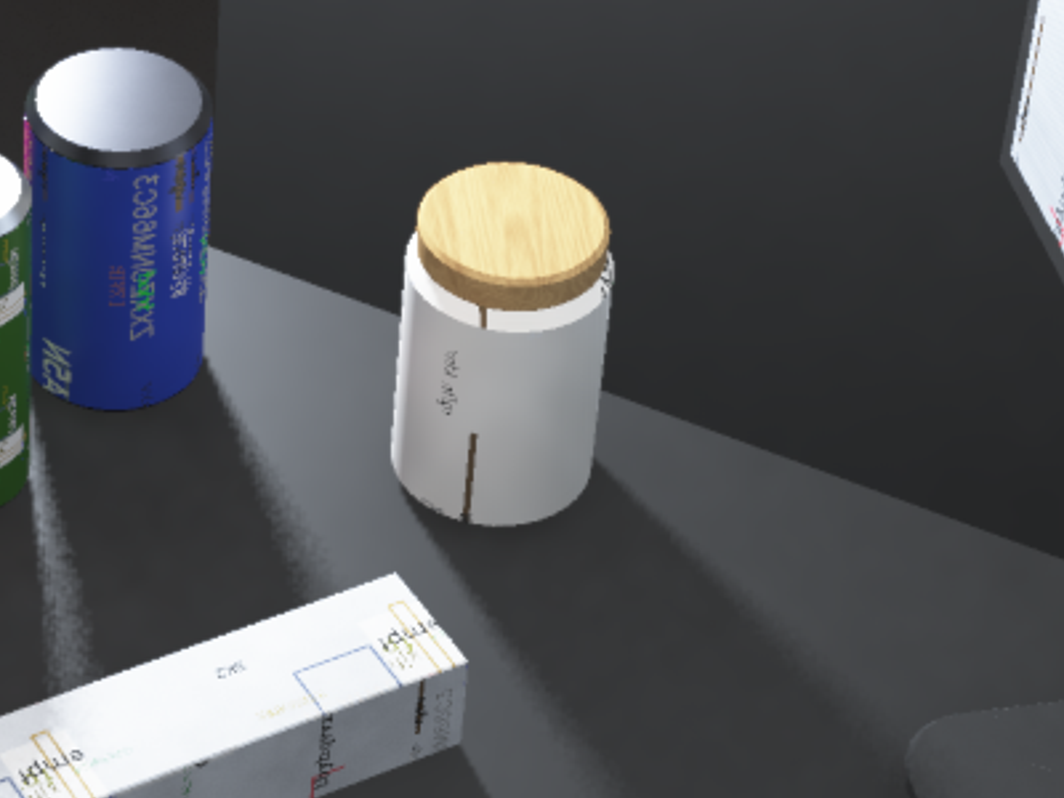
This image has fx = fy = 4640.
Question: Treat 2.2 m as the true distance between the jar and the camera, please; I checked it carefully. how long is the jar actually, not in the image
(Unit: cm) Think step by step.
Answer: Distance: about 220.0 cm (your figure)
Opposite edges: (480, 522), (521, 165)
Size in the image = sqrt((521 - 480)^2 + (522 - 165)^2) = 359 px
True size = distance * size in the image / focal length = 220.0 * 359 / 4640 = 17.0 cm
